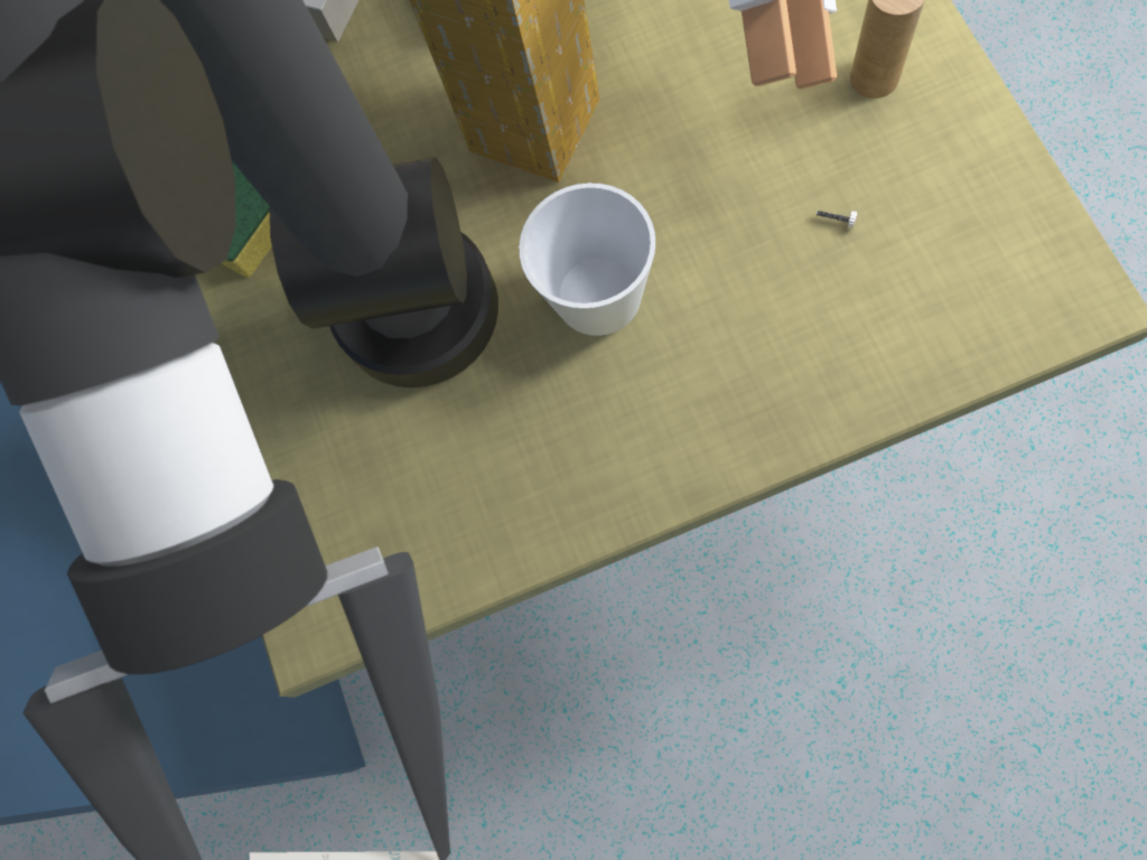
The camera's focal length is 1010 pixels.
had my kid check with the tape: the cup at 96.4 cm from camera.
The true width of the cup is 12.3 cm.
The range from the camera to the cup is 96.4 cm.
